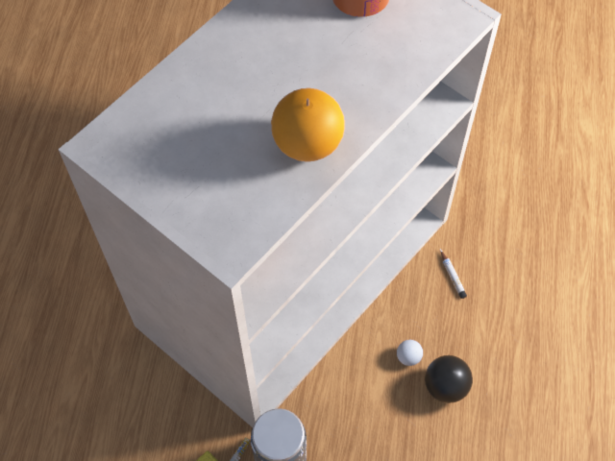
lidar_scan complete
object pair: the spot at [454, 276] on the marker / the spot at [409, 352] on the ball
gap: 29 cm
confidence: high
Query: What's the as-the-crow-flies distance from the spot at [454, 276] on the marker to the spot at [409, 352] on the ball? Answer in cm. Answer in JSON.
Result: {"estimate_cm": 29}
